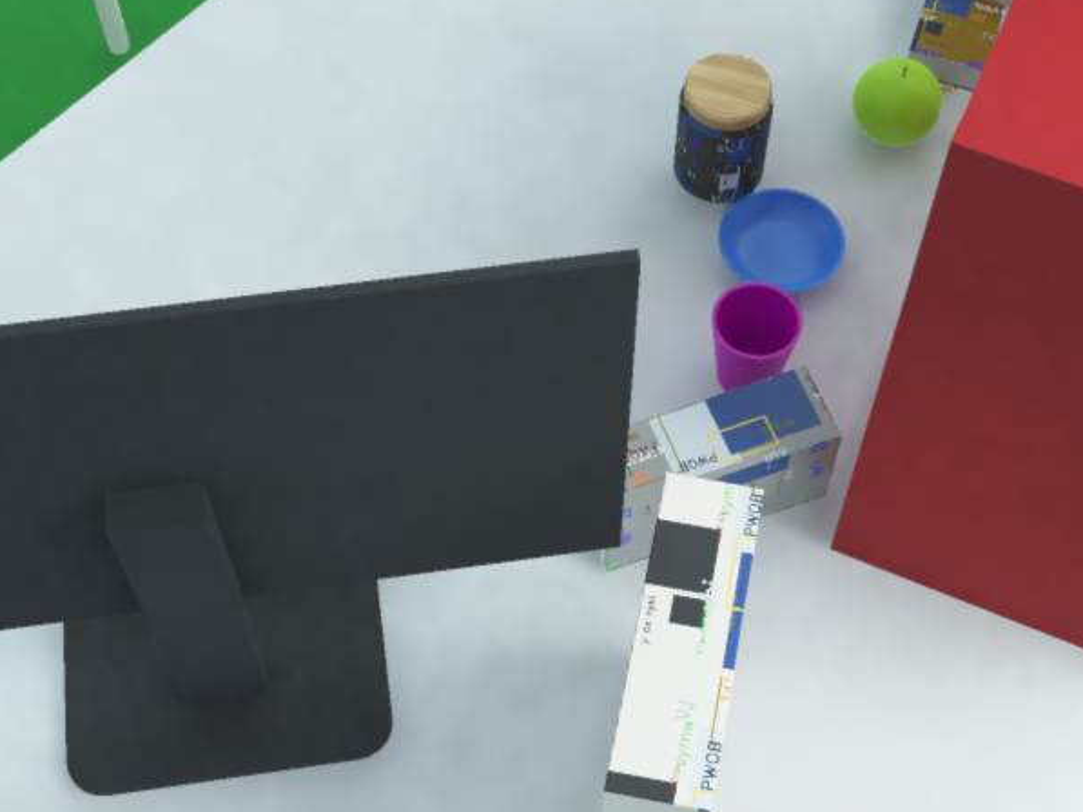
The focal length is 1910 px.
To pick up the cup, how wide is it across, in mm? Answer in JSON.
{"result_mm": 68}
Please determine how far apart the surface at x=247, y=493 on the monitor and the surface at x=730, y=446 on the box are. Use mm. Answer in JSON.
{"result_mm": 362}
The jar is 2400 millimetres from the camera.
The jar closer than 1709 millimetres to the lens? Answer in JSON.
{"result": false}
